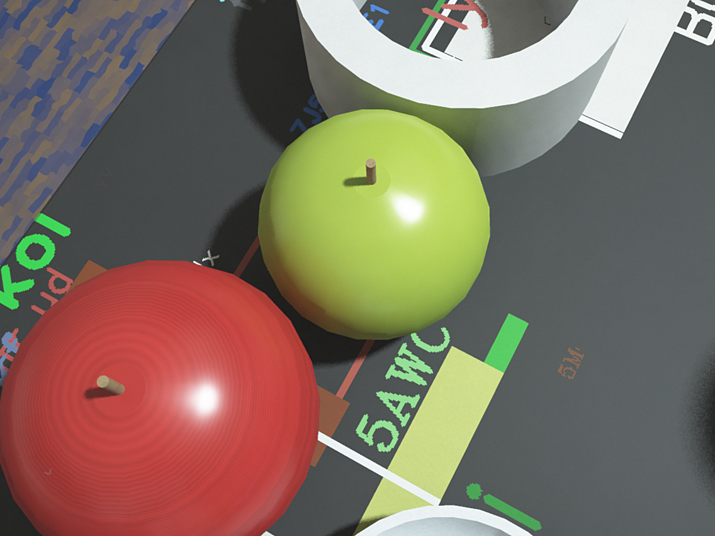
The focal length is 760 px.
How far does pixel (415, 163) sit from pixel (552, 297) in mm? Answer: 79mm
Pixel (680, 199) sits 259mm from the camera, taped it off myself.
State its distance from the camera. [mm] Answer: 259mm
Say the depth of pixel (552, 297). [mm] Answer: 250mm
